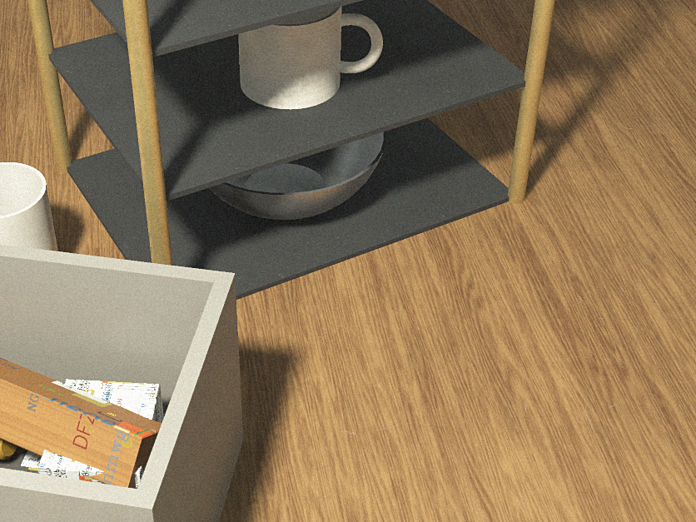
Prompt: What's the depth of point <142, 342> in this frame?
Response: 816 mm

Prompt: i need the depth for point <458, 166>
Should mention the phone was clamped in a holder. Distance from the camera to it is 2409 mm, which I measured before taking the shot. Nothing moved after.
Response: 2409 mm

